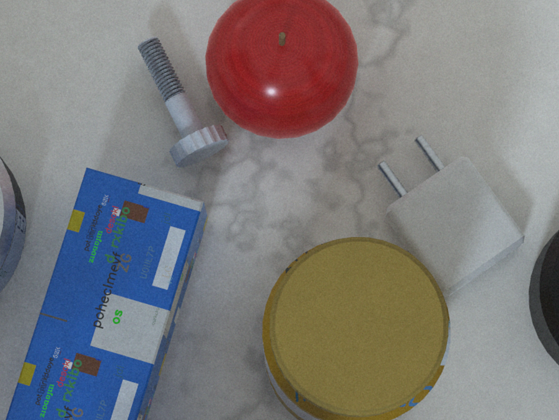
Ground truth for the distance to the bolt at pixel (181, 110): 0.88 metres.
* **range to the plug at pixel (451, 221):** 0.87 metres
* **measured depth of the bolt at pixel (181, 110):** 0.88 metres
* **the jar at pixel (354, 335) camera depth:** 0.728 metres
